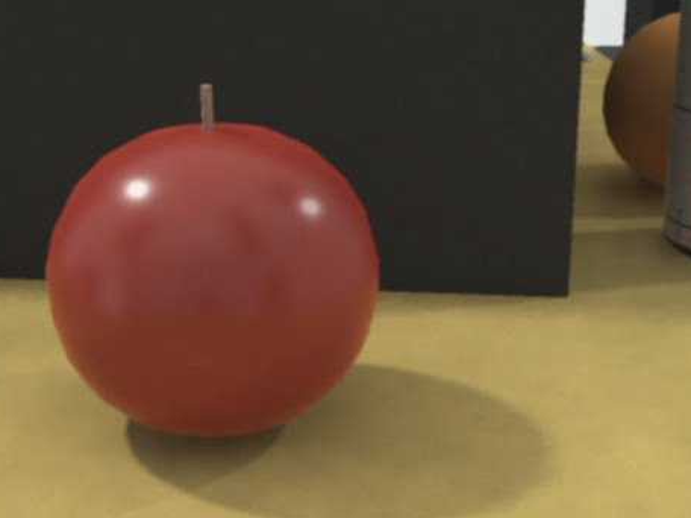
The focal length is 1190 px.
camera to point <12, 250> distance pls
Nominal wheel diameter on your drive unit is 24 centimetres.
About 38.9 centimetres.

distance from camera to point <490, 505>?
Approximately 25.7 centimetres.

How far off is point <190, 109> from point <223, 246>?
My estimate is 12.9 centimetres.

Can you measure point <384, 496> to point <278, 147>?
They're about 8.1 centimetres apart.

